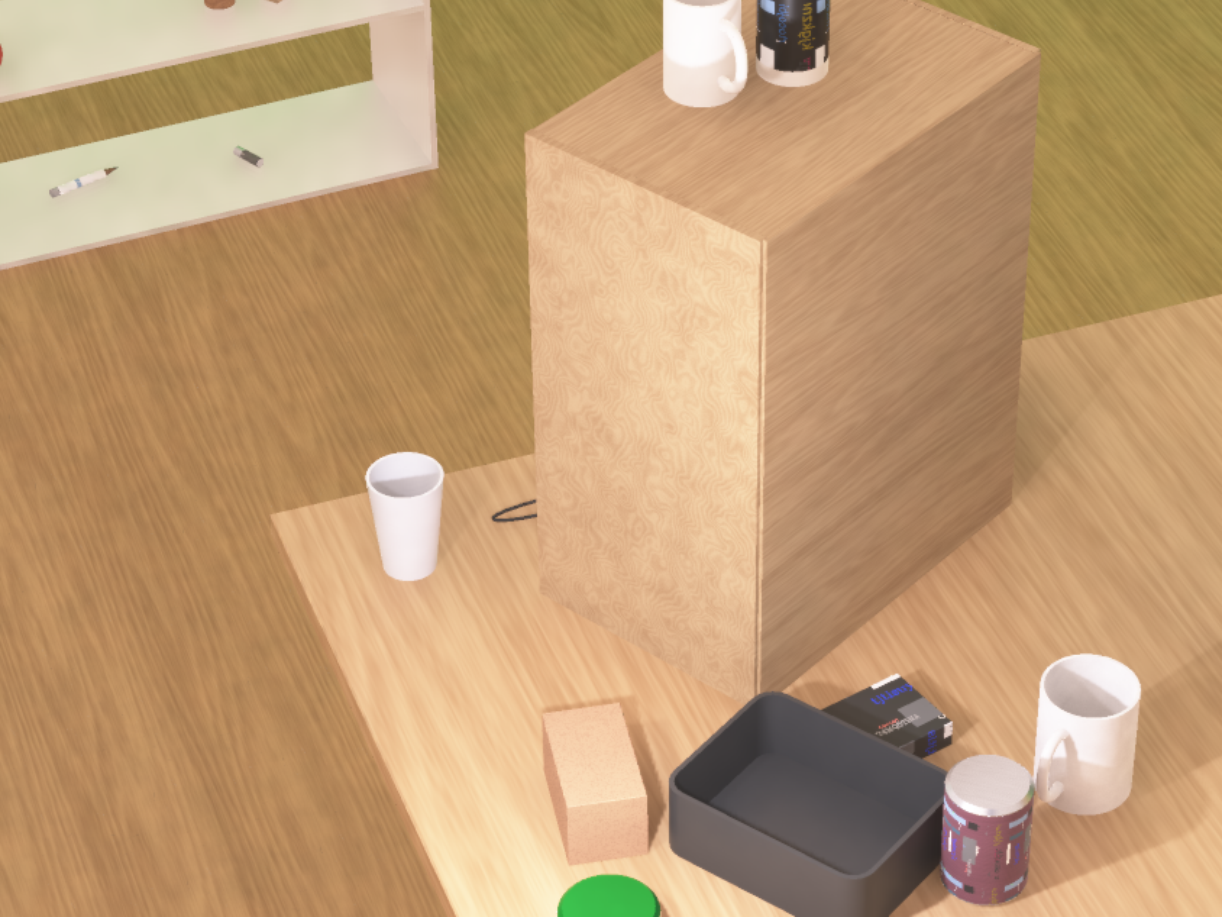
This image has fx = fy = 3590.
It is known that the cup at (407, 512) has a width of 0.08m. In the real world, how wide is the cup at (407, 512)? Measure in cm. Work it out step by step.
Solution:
Physical size ≈ 8.0 cm, as given
There's nothing to calculate: the width is 8.0 cm.
